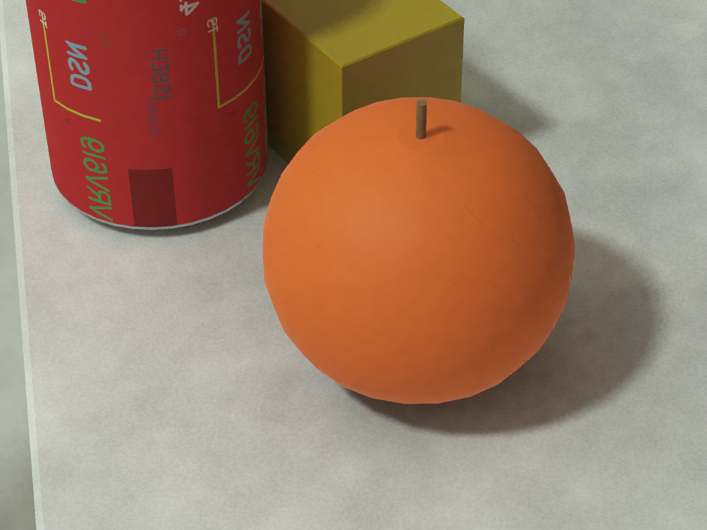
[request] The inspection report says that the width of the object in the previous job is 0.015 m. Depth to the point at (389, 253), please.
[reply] 0.413 m
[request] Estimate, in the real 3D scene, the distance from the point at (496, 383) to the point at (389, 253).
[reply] 0.054 m
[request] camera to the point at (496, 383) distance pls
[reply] 0.445 m
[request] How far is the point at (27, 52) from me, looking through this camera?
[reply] 0.583 m
